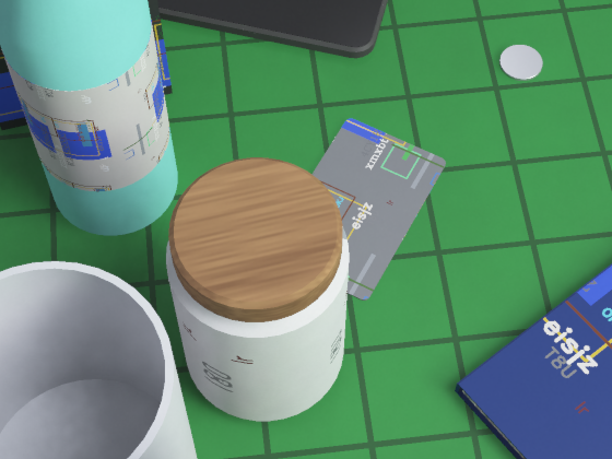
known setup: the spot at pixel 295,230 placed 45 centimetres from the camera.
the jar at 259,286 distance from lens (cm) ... 44
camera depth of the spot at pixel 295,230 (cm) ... 45
